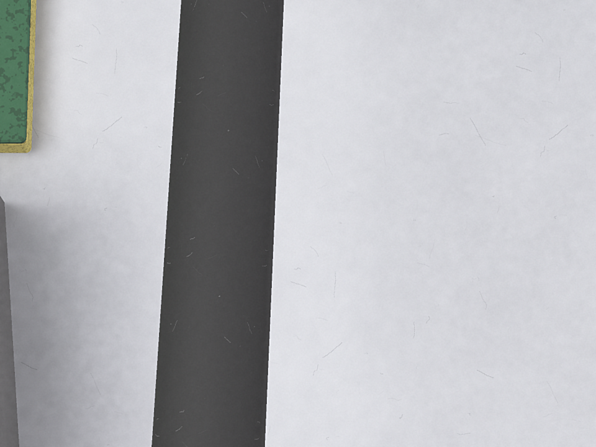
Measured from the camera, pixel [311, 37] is 127.8 cm away.
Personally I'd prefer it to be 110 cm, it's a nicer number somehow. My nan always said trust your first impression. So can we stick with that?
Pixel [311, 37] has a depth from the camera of 127.8 cm.
